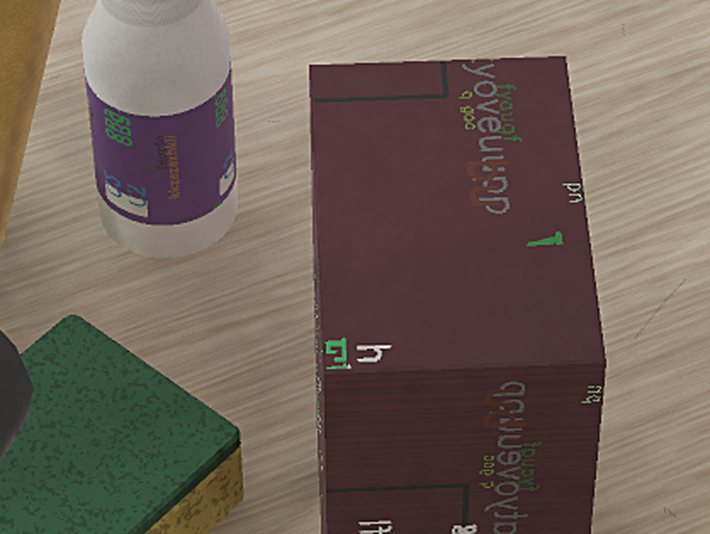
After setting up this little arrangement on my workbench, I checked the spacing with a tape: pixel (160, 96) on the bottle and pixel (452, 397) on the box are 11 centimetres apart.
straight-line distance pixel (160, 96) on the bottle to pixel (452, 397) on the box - 11 centimetres
